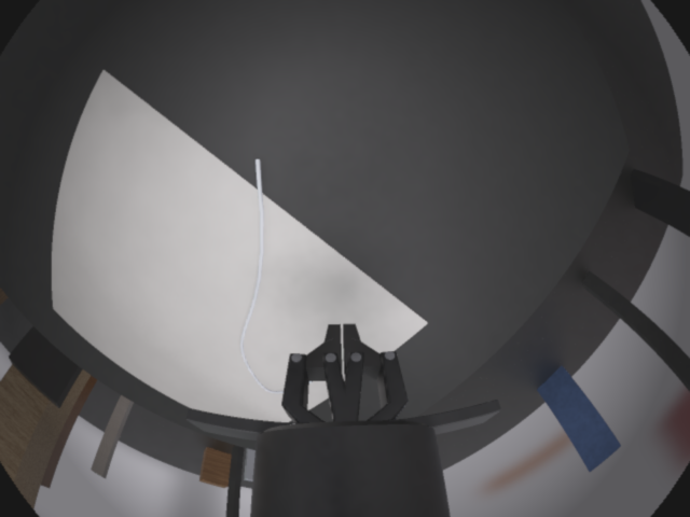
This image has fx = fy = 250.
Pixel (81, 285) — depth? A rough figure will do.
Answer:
20 cm.
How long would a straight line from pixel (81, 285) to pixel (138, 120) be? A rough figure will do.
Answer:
24 cm.
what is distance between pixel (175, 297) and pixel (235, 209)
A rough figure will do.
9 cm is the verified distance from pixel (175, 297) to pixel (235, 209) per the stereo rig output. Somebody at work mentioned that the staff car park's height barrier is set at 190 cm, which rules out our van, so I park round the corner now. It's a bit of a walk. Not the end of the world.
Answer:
9 cm.
